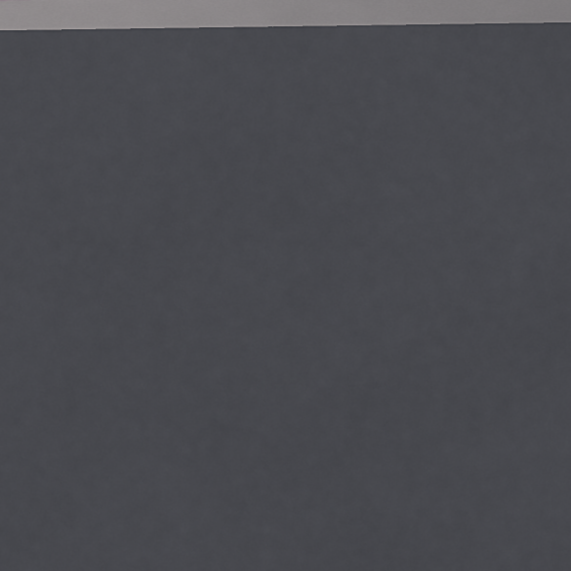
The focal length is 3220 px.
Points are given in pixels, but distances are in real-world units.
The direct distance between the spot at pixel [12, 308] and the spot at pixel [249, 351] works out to 3 inches.
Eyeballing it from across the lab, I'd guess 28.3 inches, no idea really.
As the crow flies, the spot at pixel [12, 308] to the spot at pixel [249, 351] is 3 inches.
